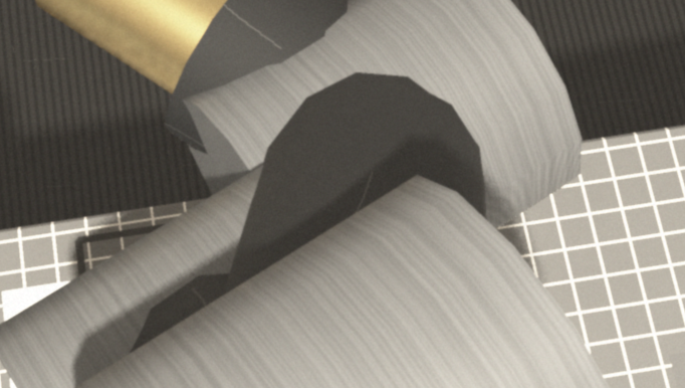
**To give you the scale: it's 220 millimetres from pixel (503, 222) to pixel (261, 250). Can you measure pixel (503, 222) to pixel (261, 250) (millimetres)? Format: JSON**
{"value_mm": 220}

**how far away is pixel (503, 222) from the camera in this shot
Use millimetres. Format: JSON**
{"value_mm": 753}

